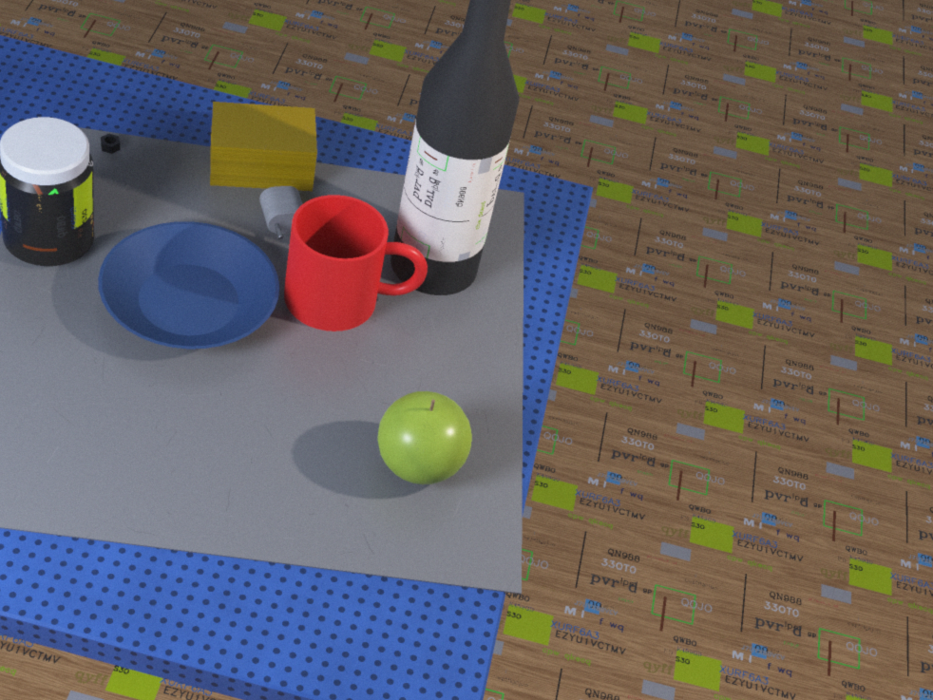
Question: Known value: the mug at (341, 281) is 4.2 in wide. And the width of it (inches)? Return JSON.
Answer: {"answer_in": 4.2}

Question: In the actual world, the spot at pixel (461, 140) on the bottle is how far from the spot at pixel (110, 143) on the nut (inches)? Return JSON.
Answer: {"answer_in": 13.9}

